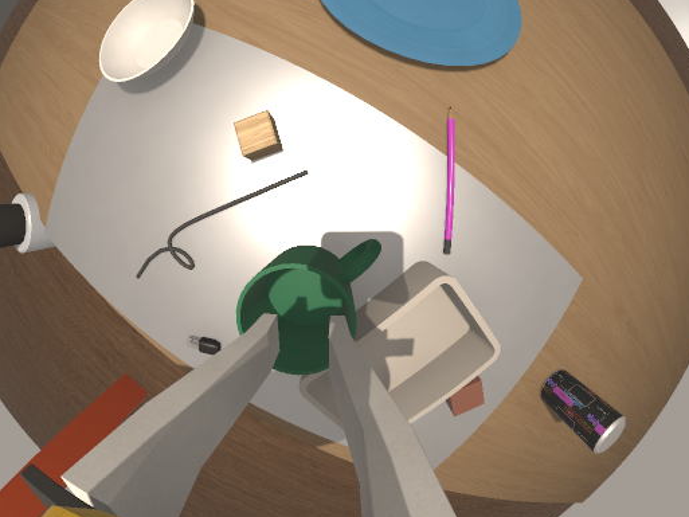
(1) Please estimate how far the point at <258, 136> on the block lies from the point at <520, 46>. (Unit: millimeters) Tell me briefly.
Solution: Estimated: 316 mm.
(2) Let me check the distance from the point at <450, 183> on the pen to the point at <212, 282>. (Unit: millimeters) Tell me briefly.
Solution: Straight line: 248 mm.
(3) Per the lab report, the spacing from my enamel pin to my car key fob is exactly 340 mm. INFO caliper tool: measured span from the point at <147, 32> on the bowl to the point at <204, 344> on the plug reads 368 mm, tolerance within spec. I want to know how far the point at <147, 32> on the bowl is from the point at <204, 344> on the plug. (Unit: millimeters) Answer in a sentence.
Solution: No need to estimate: it's 368 mm.
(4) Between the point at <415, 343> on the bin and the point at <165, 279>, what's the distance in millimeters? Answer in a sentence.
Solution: I get 268 mm.
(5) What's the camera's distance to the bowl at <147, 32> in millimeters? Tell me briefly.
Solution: Depth: 202 mm.
